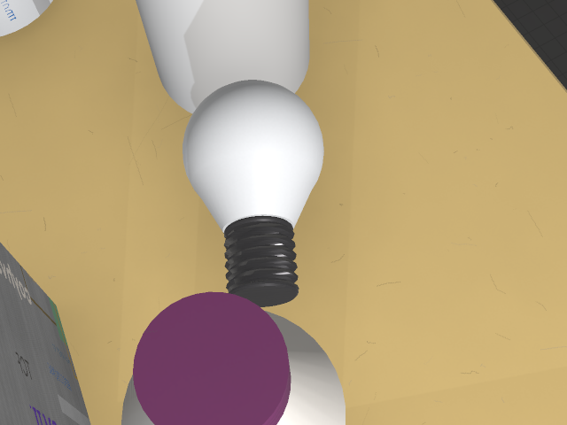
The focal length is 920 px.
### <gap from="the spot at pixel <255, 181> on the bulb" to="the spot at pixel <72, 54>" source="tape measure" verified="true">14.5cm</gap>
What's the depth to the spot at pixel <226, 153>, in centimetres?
approx. 36.9cm

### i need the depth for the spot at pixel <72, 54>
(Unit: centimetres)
approx. 45.7cm

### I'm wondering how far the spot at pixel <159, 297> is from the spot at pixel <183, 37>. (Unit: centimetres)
approx. 11.4cm

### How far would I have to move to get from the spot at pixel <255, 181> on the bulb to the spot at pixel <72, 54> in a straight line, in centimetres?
14.5cm

